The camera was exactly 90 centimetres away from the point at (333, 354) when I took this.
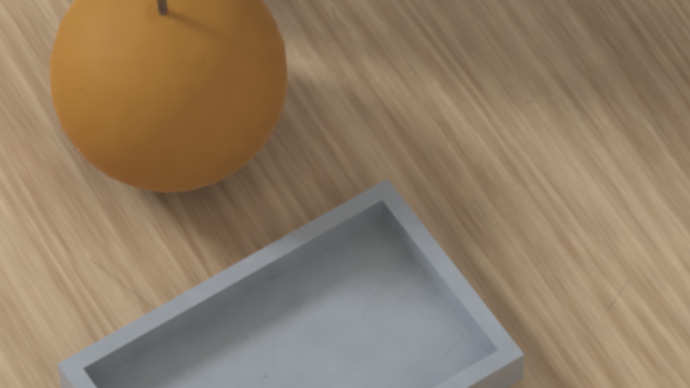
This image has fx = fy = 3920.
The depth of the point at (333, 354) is 90 centimetres.
